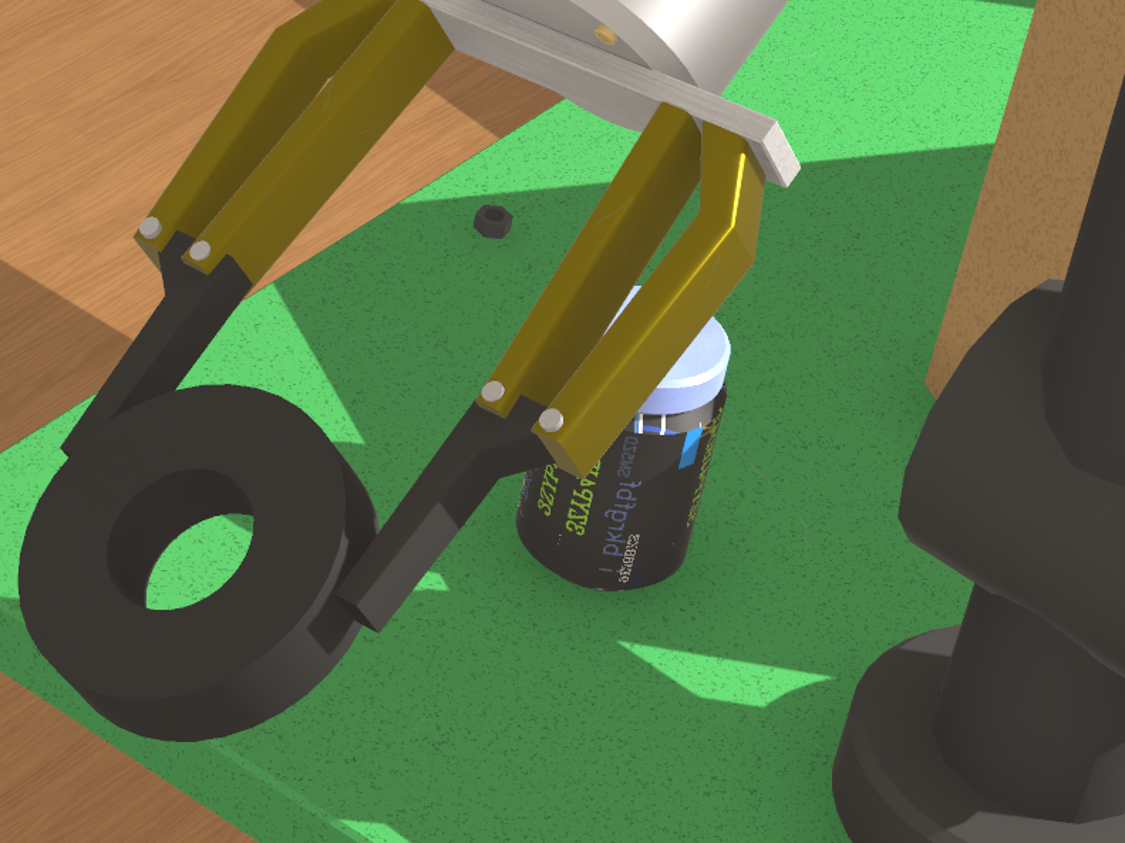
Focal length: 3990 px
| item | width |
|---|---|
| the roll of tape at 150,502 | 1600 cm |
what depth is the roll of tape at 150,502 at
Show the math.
1600 cm can't be right, so I'll go by the picture.
True size ≈ 7.1 cm
Opposite edges: (75, 689), (327, 436)
Size in the image = √((327 - 75)² + (689 - 436)²) = 357 px
Depth = focal length · true size / size in the image = 3990 · 7.1 / 357 = 79.4 cm
